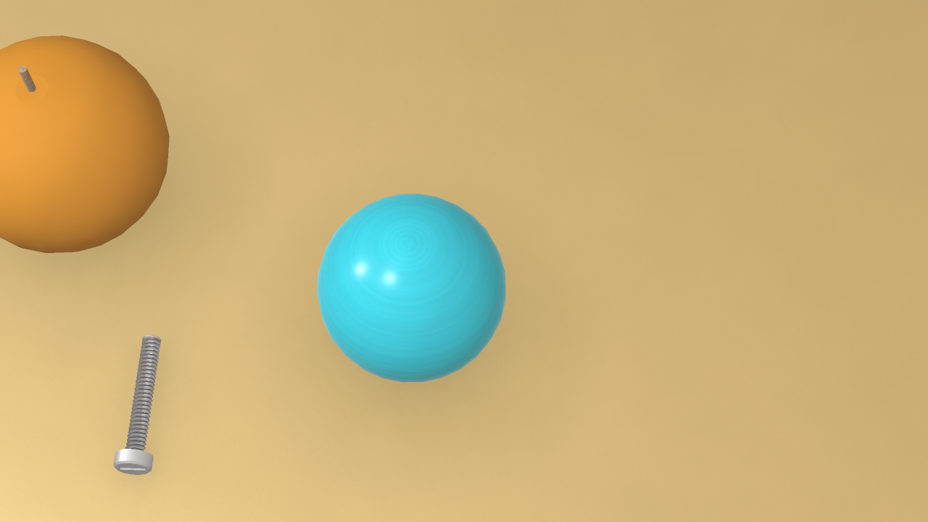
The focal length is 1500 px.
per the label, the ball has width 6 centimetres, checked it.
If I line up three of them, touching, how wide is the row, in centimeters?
18

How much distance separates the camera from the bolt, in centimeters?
50

